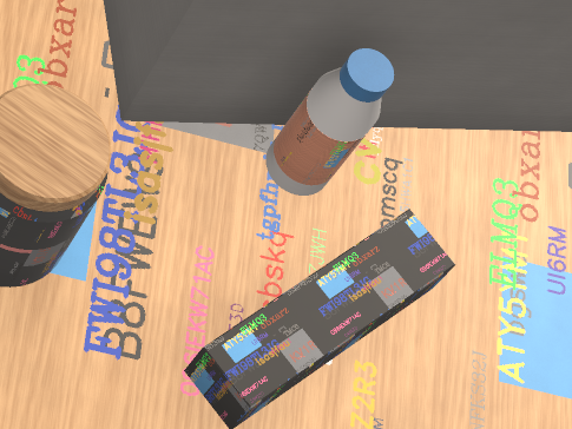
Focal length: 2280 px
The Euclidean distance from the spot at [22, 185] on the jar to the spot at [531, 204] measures 0.4 m.
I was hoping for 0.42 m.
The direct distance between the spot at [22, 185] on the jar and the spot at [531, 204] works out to 0.4 m.
